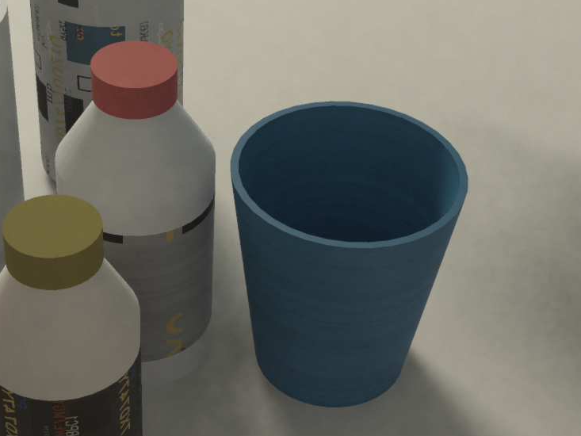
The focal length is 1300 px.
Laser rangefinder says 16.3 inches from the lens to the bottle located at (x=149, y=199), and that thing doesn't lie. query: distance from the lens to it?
Depth: 16.3 inches.
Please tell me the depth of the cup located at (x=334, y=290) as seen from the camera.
16.4 inches.
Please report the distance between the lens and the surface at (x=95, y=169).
The camera is 16.3 inches from the surface at (x=95, y=169).
